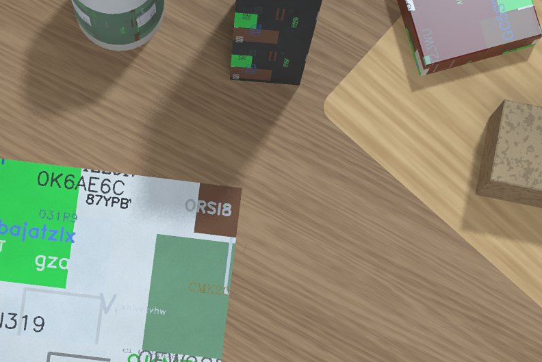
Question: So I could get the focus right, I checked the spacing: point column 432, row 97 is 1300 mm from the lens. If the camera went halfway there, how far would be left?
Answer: That would be 650 mm.

